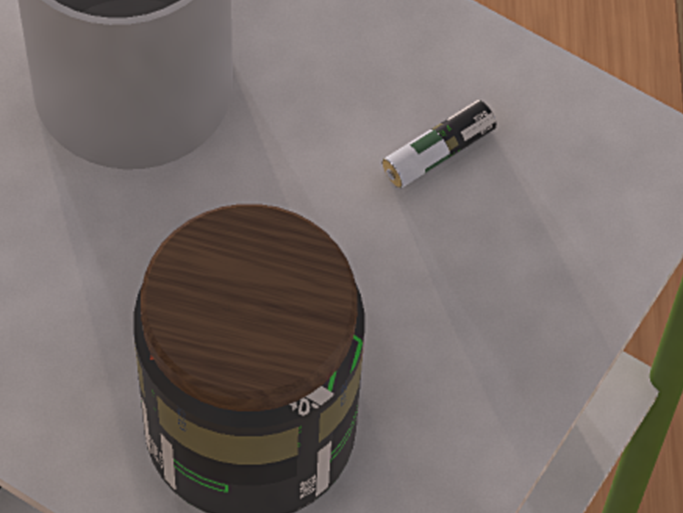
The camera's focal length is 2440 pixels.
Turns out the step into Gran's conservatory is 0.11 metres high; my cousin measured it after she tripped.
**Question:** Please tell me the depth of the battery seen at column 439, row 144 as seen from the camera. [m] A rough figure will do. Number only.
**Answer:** 1.02

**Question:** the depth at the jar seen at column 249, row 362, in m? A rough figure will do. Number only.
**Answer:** 0.85

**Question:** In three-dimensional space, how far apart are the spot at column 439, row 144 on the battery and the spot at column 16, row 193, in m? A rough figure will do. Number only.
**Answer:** 0.18

